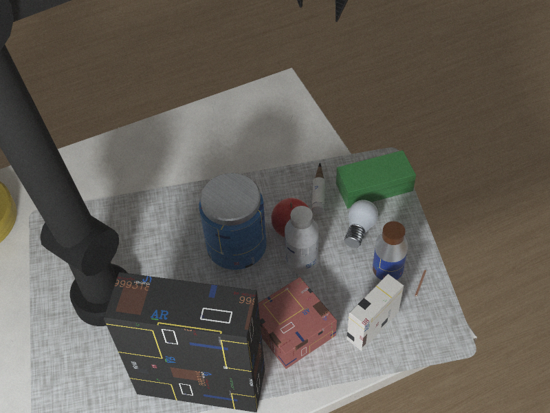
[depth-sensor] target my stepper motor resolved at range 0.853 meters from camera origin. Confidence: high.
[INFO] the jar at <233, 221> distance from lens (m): 1.039
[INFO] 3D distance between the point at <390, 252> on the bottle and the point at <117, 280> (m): 0.373
